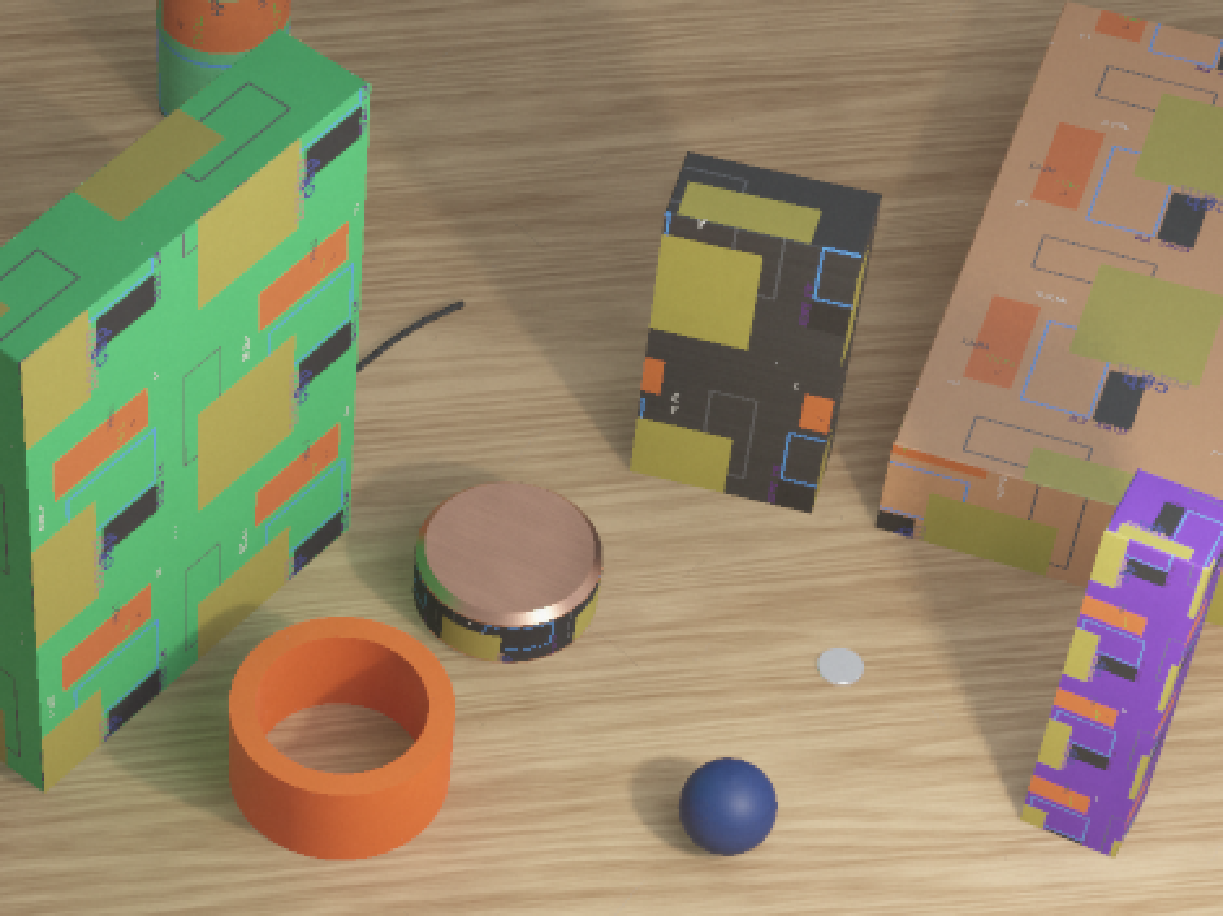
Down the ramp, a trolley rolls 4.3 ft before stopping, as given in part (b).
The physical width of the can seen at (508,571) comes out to 0.3 ft.
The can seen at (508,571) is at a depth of 5.9 ft.
